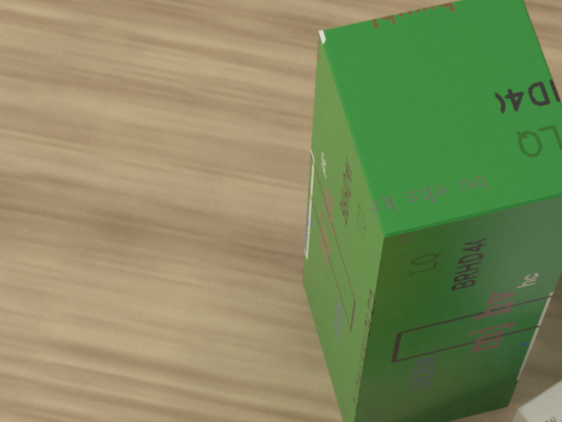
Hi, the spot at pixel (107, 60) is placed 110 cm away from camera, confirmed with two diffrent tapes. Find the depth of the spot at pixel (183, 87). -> 109.3 cm
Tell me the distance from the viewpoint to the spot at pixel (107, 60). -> 110 cm
